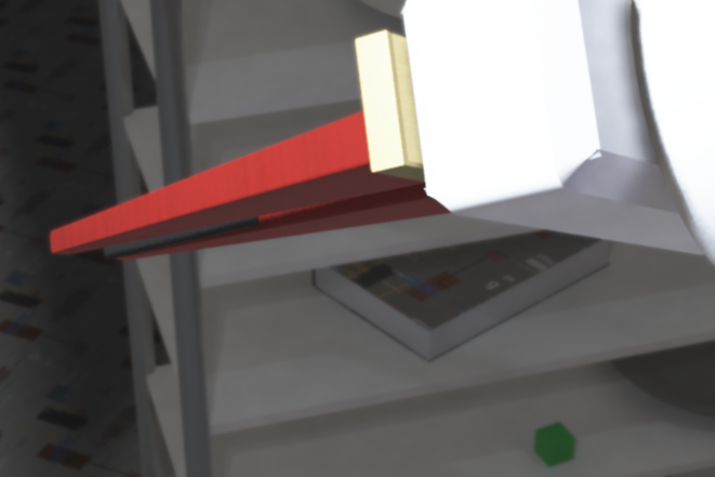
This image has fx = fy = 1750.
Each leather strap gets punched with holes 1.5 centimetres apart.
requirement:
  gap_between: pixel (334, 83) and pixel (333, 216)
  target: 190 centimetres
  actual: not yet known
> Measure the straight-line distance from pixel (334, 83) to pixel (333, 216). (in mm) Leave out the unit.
906
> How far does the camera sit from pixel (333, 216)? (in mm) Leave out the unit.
308
